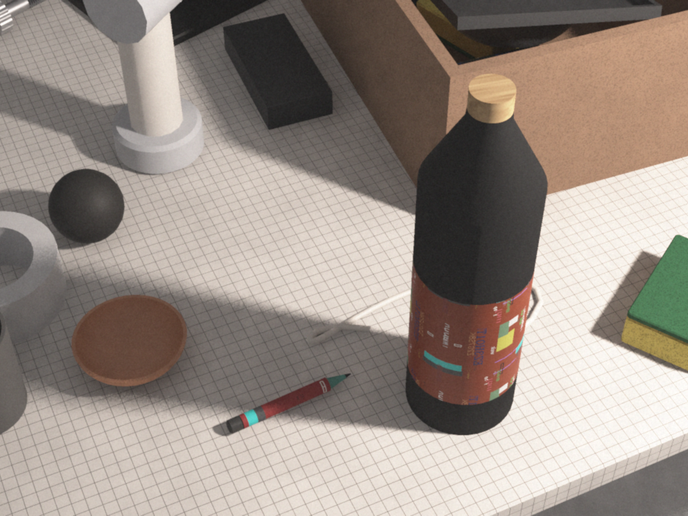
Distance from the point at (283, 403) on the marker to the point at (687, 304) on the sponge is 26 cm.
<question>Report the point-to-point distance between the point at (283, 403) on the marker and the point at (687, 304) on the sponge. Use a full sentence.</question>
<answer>The Euclidean distance from the point at (283, 403) on the marker to the point at (687, 304) on the sponge measures 26 cm.</answer>
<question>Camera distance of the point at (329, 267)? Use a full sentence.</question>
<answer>The camera sees the point at (329, 267) at a depth of 82.7 cm.</answer>
